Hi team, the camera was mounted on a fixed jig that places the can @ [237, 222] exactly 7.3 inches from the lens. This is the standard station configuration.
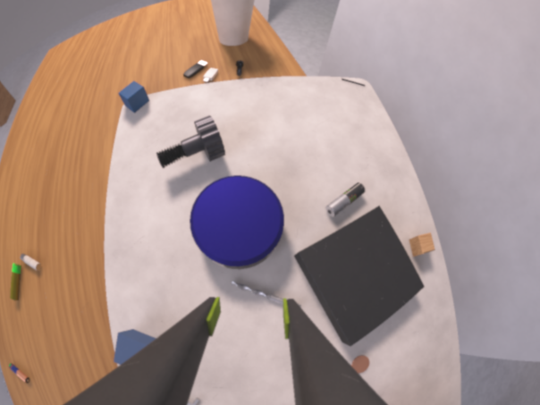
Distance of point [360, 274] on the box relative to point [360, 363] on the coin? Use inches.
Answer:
3.5 inches
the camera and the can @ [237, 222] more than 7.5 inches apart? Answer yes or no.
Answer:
no
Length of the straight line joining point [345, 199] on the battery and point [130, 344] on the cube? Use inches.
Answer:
Straight line: 9.2 inches.
